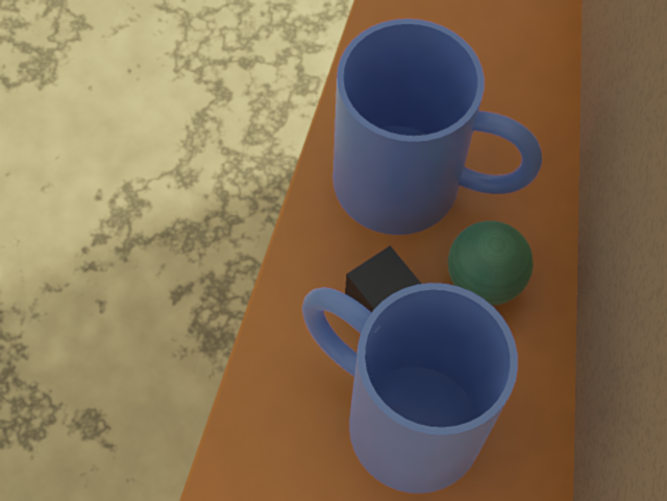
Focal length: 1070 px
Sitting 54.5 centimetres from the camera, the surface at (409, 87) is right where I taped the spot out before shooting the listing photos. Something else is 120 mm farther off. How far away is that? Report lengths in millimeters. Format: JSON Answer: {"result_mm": 665}
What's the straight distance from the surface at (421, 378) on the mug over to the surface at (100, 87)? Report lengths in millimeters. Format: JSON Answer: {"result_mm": 1156}
